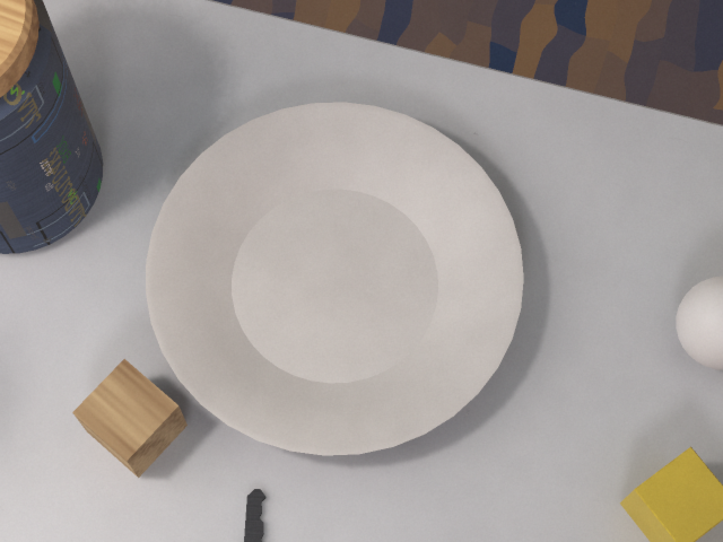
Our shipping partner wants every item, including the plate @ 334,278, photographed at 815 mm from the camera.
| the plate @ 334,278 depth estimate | 583 mm |
